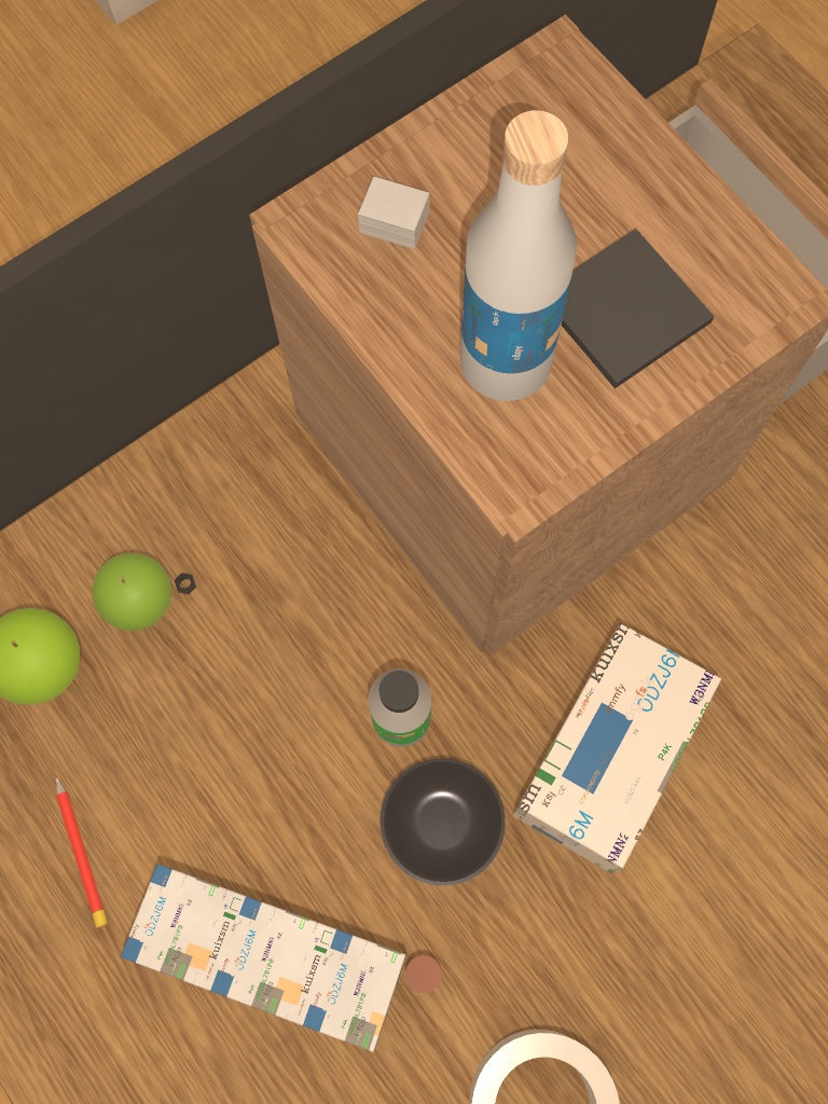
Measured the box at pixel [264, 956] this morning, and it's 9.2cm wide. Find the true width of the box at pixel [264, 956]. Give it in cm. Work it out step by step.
True size ≈ 9.2 cm, as given
There's nothing to calculate: the width is 9.2 cm.
